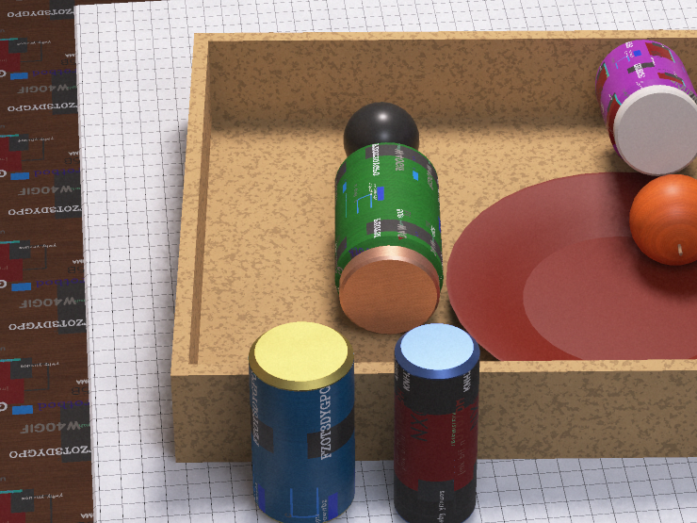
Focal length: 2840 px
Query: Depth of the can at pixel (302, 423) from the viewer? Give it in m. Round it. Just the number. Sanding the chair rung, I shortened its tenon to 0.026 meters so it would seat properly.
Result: 1.8
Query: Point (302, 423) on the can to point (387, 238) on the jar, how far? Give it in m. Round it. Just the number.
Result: 0.2
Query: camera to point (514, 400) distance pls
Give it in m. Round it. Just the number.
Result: 1.8
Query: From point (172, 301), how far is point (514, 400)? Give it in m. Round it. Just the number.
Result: 0.3
